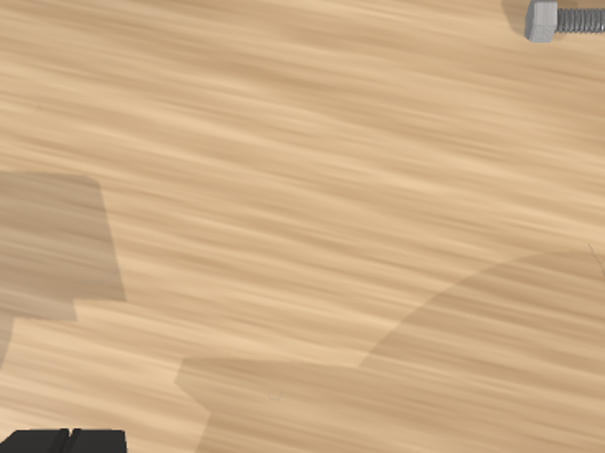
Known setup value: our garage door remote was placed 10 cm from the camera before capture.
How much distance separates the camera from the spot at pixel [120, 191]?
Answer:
14.9 cm.
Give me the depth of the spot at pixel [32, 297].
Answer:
14.8 cm.
